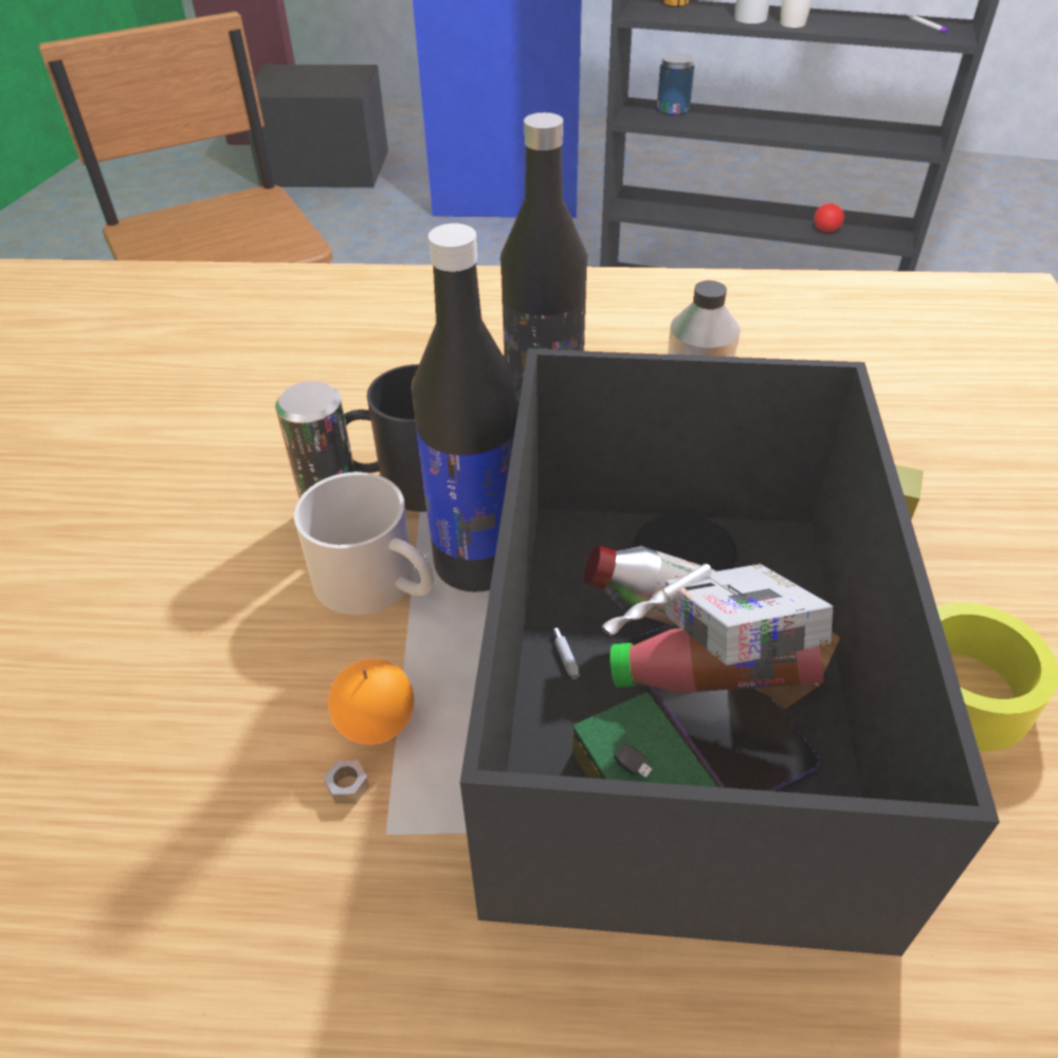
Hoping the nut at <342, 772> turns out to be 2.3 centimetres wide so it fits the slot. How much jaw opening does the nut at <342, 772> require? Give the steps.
Distance: about 63.0 cm
Opposite edges: (329, 790), (364, 772)
Apparent span = sqrt((364 - 329)^2 + (790 - 772)^2) = 39 px
Focal length: about 920 px
Physical span = distance * apparent span / focal length = 63.0 * 39 / 920 = 2.7 cm
